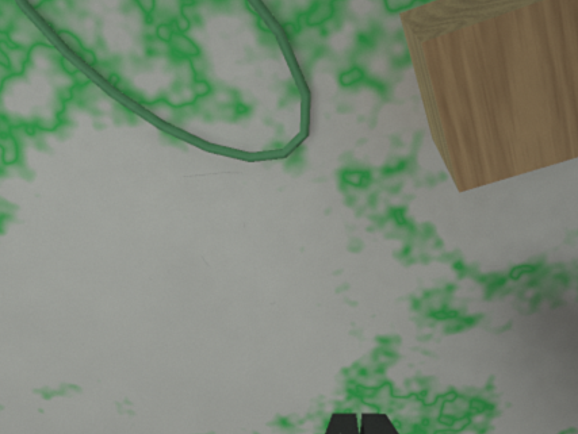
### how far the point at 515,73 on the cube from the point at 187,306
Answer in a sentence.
A straight line from the point at 515,73 on the cube to the point at 187,306 would be 13.5 cm long.

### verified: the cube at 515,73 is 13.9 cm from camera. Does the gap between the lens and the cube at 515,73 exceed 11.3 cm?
Yes

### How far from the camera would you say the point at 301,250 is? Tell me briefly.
The point at 301,250 sits 21 cm from the camera.

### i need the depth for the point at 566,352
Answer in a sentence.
The distance from the camera to the point at 566,352 is 22.7 cm.

